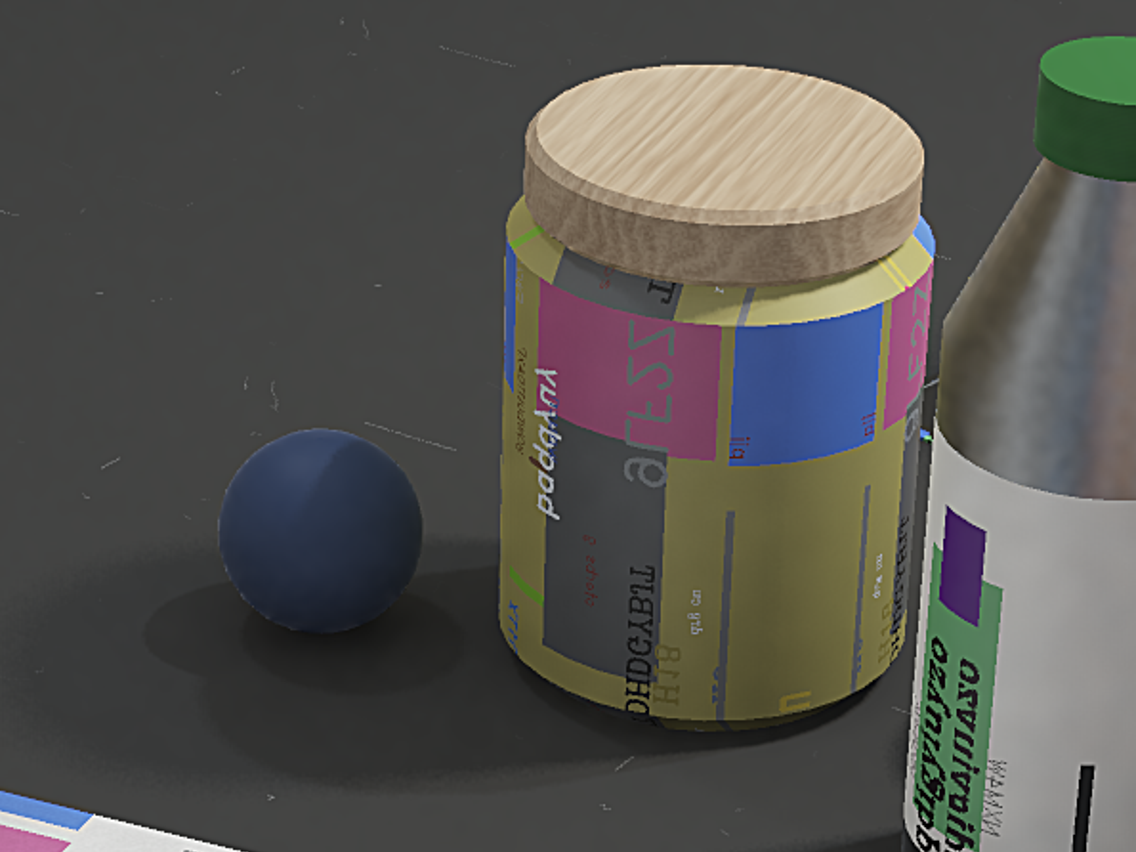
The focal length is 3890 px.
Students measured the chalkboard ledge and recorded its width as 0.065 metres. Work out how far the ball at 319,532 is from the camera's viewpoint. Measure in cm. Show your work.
True size ≈ 3.9 cm
Opposite edges: (218, 532), (422, 532)
Apparent size = 422 - 218 = 204 px
Distance = focal length * true size / apparent size = 3890 * 3.9 / 204 = 74.4 cm
